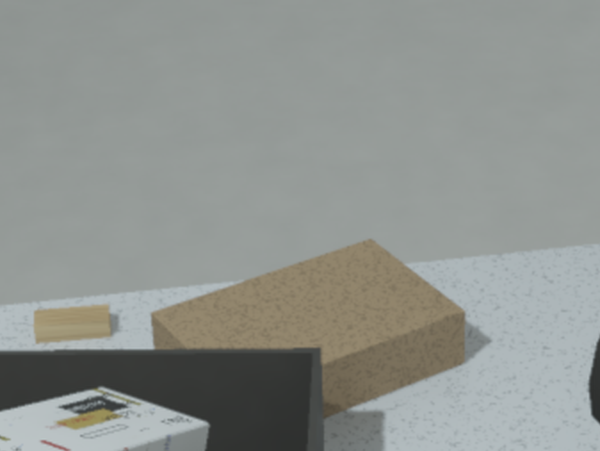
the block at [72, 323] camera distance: 40in
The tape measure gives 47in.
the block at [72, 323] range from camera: 47in
